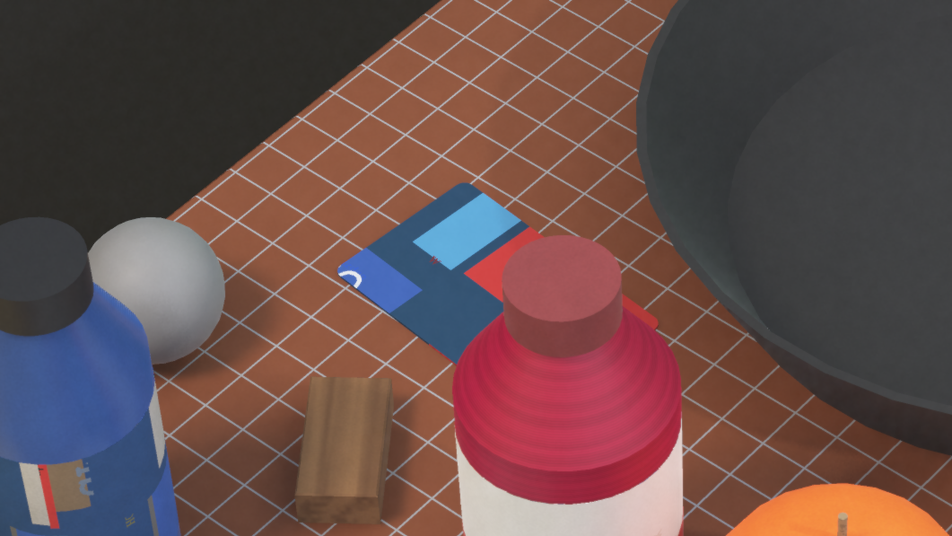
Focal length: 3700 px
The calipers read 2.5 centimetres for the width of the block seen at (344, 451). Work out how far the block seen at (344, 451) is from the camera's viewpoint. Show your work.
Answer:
Real span: about 2.5 cm (as stated)
Opposite edges: (302, 445), (387, 455)
Span in pixels = sqrt((387 - 302)^2 + (455 - 445)^2) = 86 px
Depth = focal length * real span / span in pixels = 3700 * 2.5 / 86 = 107.6 cm
